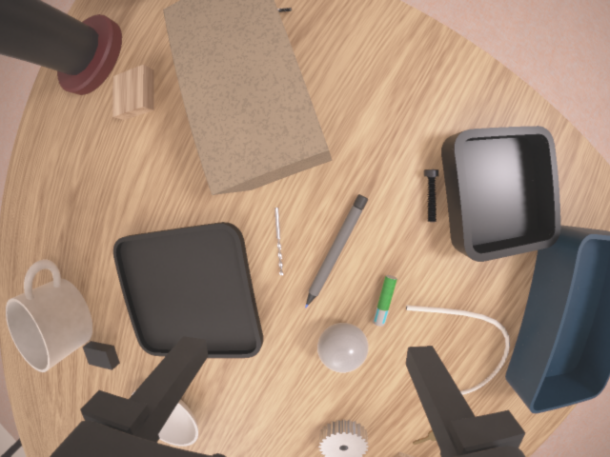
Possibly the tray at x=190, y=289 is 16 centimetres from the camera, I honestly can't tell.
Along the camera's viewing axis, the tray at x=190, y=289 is 27 centimetres out.
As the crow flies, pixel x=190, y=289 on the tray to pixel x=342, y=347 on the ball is 15 centimetres.
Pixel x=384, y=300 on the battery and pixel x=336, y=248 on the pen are 6 centimetres apart.
